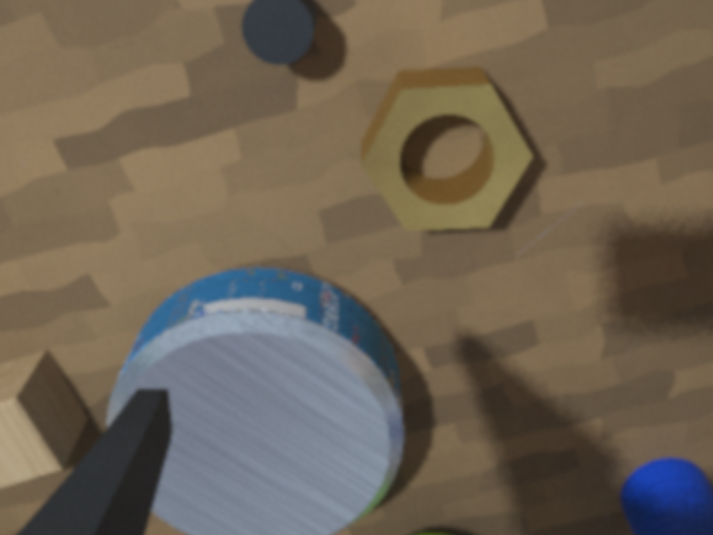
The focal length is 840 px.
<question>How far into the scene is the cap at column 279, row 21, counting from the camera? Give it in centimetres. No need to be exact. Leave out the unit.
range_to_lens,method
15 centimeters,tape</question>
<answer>15</answer>
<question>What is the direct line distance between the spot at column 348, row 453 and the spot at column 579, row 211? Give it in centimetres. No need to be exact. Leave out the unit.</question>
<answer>7</answer>
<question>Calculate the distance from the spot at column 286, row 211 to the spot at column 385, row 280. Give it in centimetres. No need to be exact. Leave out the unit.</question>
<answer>3</answer>
